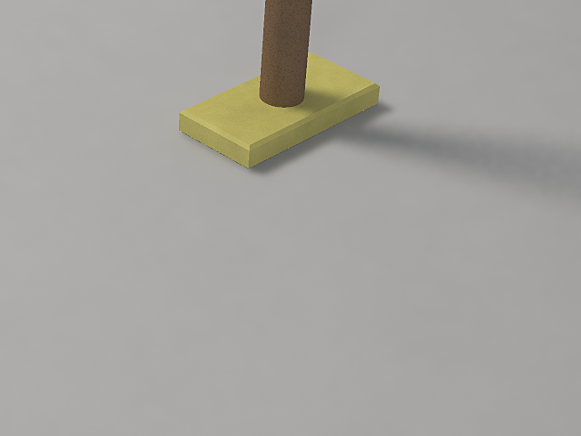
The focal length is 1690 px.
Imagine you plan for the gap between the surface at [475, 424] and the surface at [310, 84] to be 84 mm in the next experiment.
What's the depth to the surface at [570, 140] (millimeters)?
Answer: 961 millimetres
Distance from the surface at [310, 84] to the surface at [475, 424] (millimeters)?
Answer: 281 millimetres
